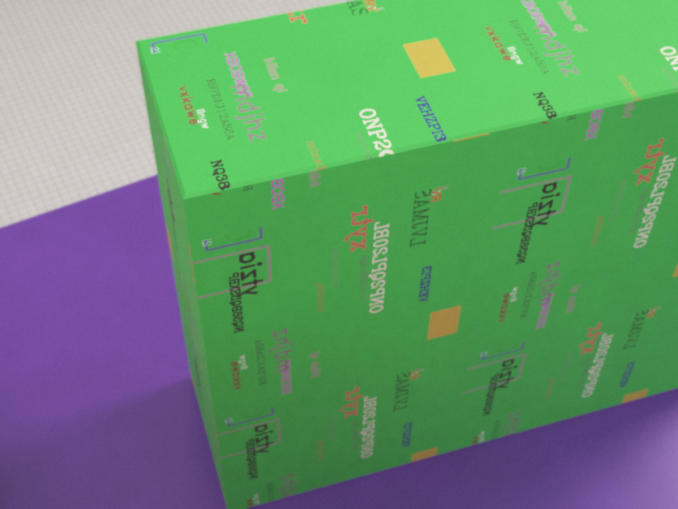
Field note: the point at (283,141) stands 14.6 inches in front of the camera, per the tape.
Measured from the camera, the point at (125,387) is 22.6 inches away.
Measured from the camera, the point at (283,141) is 14.6 inches away.
